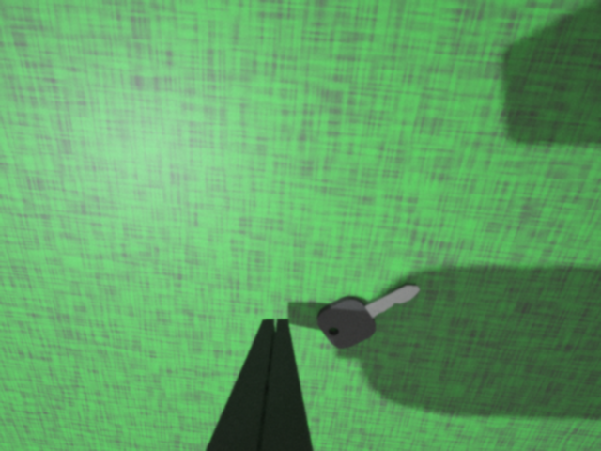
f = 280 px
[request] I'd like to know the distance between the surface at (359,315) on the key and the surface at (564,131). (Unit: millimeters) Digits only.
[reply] 85
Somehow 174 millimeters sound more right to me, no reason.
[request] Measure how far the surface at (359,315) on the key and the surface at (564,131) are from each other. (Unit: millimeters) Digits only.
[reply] 85
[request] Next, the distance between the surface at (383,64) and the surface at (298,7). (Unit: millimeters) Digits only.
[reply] 28
